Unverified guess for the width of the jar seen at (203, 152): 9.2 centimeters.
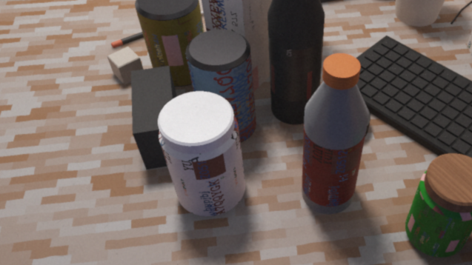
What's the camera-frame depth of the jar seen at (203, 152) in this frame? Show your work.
Real size ≈ 6.9 cm
Opposite edges: (167, 165), (239, 142)
Size in the image = √((239 - 167)² + (165 - 142)²) = 76 px
Focal length ≈ 480 px
Distance = focal length · real size / size in the image = 480 · 6.9 / 76 = 43.6 cm
